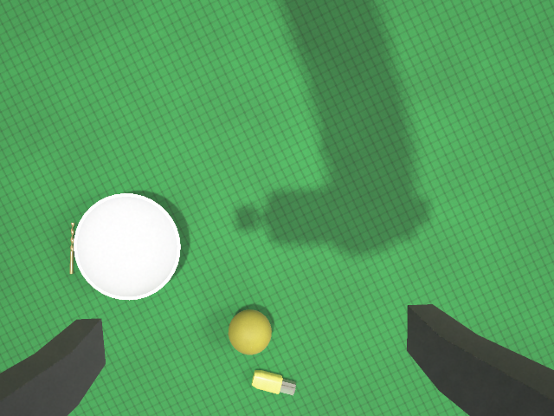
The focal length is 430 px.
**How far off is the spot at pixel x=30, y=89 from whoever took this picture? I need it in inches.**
16.4

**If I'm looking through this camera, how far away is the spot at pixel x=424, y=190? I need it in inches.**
17.4

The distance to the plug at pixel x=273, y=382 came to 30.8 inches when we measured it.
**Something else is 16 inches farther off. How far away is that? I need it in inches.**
46.8

